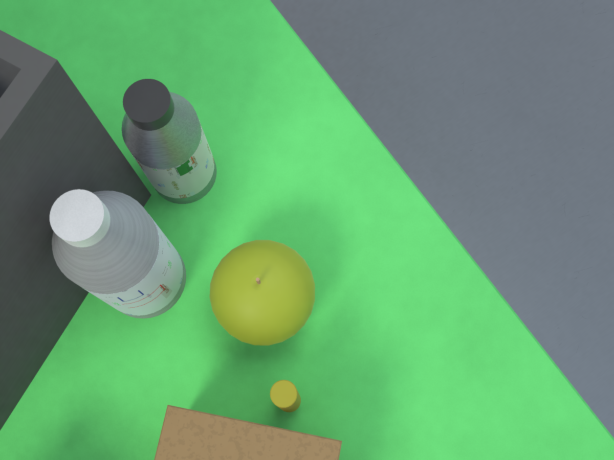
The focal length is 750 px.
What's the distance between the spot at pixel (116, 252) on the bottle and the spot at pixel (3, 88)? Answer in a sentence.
In the real scene, the spot at pixel (116, 252) on the bottle and the spot at pixel (3, 88) are separated by 4.7 inches, point to point.

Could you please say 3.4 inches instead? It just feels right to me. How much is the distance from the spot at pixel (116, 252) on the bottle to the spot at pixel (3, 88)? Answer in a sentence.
In the real scene, the spot at pixel (116, 252) on the bottle and the spot at pixel (3, 88) are separated by 4.7 inches, point to point.

